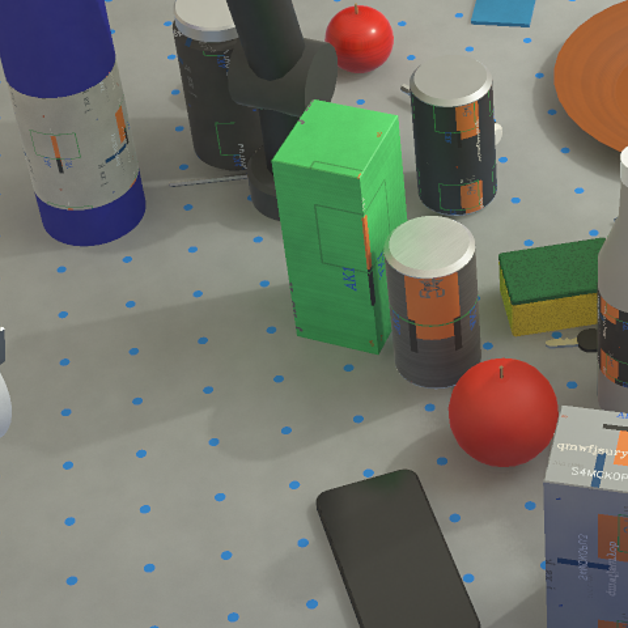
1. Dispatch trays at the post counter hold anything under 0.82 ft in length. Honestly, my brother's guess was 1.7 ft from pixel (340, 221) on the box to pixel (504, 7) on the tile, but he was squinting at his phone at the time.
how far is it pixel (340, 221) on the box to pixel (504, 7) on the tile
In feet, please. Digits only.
1.6
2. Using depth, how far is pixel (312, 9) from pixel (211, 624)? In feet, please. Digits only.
2.3
